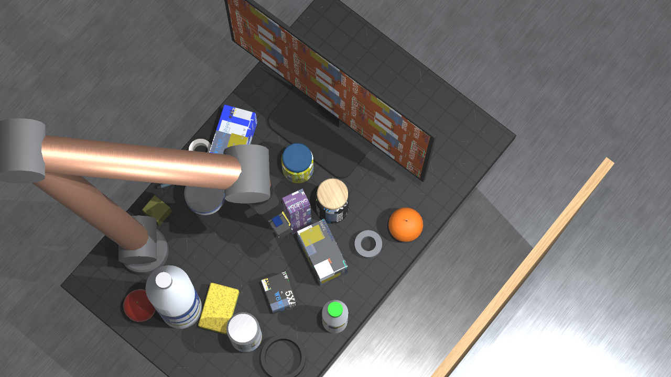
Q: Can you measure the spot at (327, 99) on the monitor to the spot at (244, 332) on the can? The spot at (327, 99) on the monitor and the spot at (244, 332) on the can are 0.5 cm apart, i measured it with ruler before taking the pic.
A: I think there's been a mix-up: it looks like 0.5 meters, not 0.5 cm.
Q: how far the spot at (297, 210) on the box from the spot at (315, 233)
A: About 0.12 meters, straight-line.
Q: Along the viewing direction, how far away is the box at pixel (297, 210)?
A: Somewhere near 2.7 meters.
